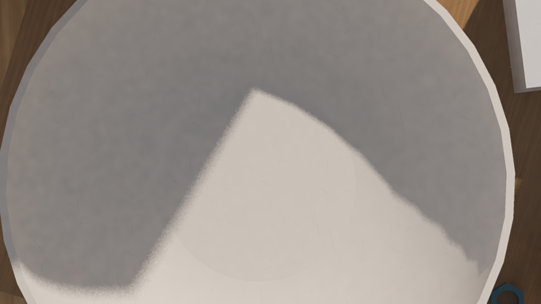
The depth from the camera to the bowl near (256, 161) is 0.71 m.
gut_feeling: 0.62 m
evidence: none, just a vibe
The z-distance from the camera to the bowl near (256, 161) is 0.71 m.
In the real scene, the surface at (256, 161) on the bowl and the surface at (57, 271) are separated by 0.09 m, point to point.
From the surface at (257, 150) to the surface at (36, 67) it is 0.1 m.
